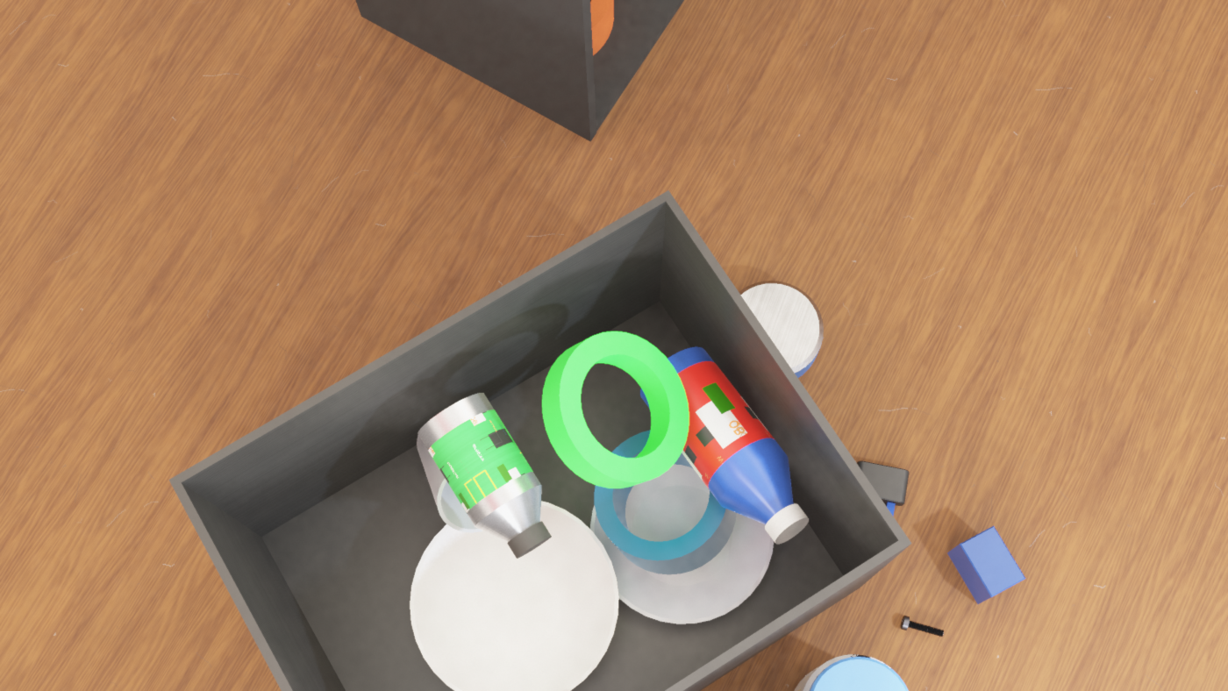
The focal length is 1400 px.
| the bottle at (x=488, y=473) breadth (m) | 0.055 |
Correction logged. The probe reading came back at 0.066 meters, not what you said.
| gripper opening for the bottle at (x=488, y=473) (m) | 0.066 |
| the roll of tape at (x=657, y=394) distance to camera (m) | 1.236 |
